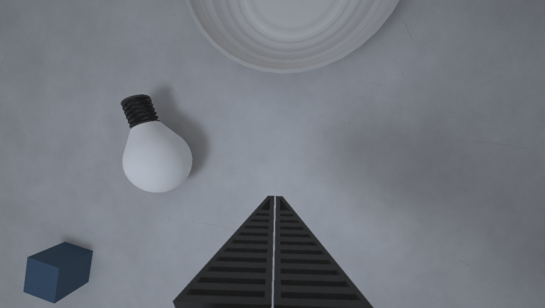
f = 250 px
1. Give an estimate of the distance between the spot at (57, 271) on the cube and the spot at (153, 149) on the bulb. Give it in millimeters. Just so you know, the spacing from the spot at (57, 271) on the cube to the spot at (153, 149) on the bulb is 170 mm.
170
